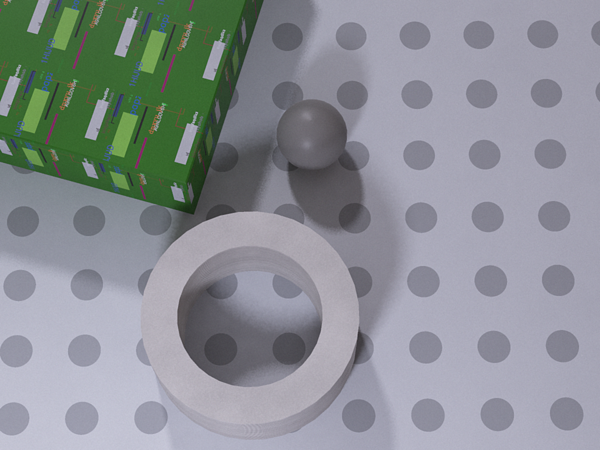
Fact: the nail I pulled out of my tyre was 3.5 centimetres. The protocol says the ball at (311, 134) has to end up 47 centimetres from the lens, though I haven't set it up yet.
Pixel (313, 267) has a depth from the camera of 78.2 centimetres.
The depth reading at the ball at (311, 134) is 81.5 centimetres.
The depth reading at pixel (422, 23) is 87.7 centimetres.
